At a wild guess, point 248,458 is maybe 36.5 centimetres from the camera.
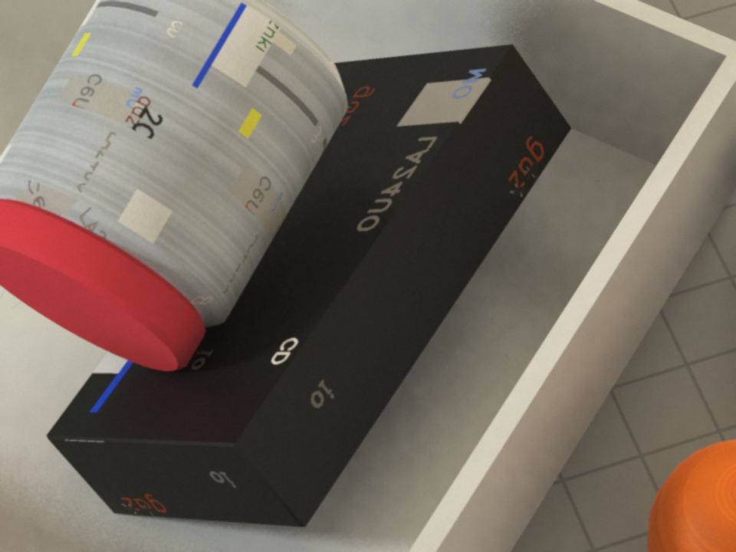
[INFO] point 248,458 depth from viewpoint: 82.9 centimetres
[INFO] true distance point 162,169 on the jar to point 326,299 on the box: 6.6 centimetres
